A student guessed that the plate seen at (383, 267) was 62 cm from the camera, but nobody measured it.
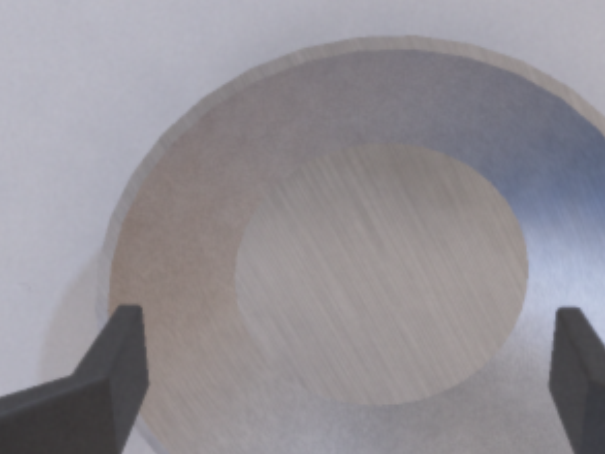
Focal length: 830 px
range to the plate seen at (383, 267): 21.9 cm
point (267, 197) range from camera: 21.2 cm
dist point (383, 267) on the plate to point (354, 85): 5.5 cm
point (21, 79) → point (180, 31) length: 4.1 cm
